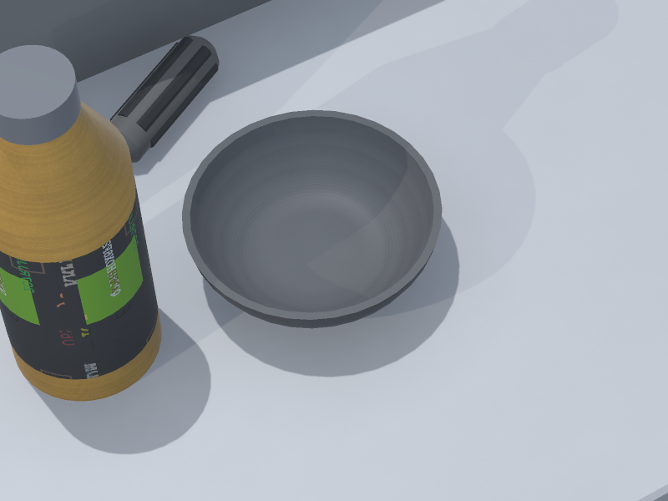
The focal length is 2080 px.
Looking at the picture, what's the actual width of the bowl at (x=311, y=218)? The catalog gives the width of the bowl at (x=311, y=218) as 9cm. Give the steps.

Physical span = 9.0 cm (your figure)
There's nothing to calculate: the width is 9.0 cm.
